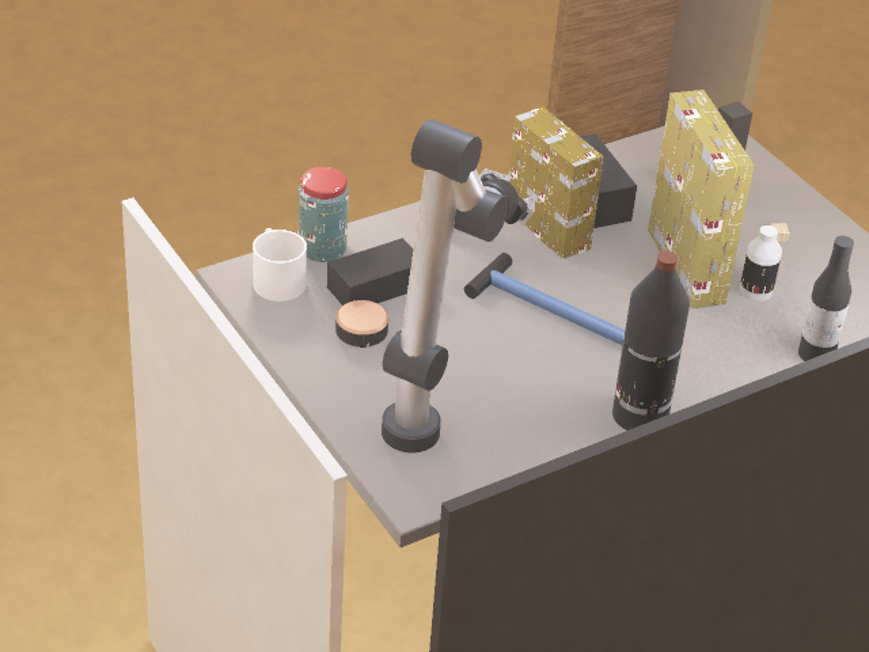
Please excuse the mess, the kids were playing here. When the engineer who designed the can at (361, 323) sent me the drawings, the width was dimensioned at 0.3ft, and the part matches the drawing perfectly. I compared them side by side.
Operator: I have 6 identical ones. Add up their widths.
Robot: 1.8ft
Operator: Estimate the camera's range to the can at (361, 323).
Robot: 10.8ft
